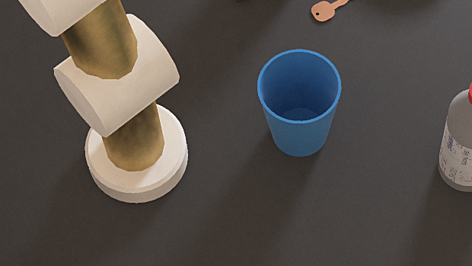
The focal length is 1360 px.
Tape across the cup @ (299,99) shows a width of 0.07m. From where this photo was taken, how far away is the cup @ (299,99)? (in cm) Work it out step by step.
Actual size ≈ 7.0 cm, as given
Opposite edges: (257, 89), (333, 113)
Size in pixels = √((333 − 257)² + (113 − 89)²) = 80 px
Depth = focal length × actual size ÷ size in pixels = 1360 × 7.0 ÷ 80 = 119.0 cm
